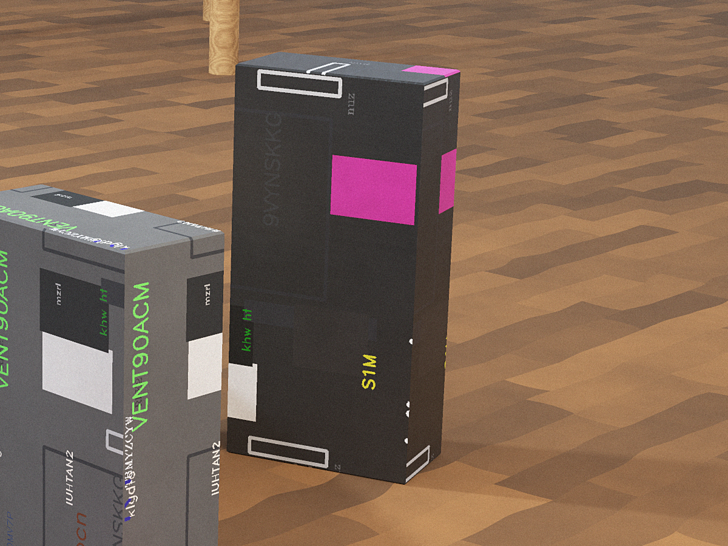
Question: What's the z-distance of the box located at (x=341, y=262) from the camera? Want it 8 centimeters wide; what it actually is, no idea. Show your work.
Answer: Physical span ≈ 9.4 cm
Opposite edges: (231, 262), (449, 273)
Apparent span = √((449 - 231)² + (273 - 262)²) = 218 px
Focal length ≈ 1980 px
Depth = focal length × physical span / apparent span = 1980 × 9.4 / 218 = 85.4 cm
